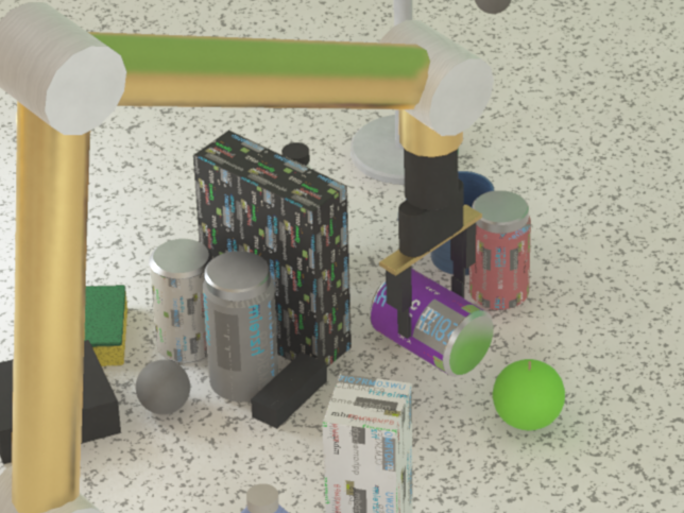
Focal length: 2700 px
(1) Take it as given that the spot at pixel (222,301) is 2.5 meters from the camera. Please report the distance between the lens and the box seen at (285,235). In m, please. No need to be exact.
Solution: 2.5 meters
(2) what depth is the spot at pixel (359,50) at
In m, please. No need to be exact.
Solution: 2.2 meters
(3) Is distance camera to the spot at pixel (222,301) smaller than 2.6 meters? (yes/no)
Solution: yes
